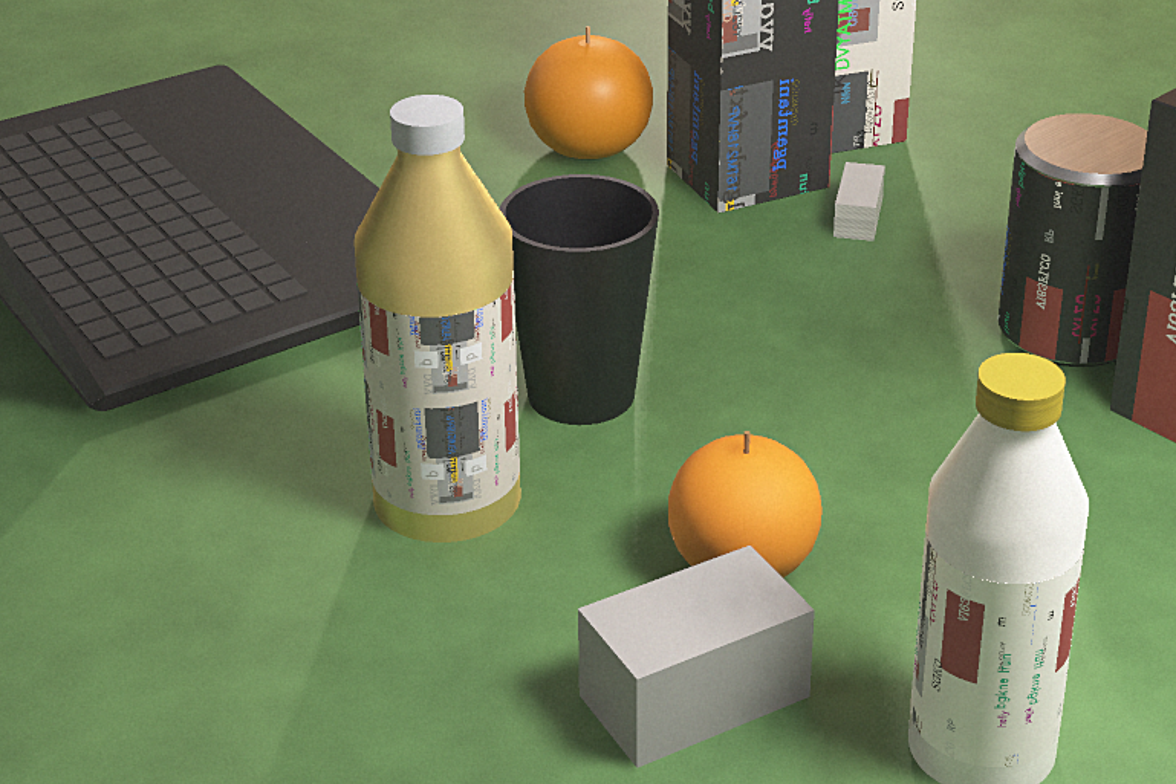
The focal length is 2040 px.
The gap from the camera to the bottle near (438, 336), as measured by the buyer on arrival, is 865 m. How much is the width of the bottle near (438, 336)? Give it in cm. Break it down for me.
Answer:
865 m can't be right, so I'll go by the picture.
Depth ≈ 86.5 cm
Opposite edges: (359, 322), (514, 315)
Size in the image = √((514 − 359)² + (322 − 315)²) = 155 px
True size = depth × size in the image / focal length = 86.5 × 155 / 2040 = 6.6 cm
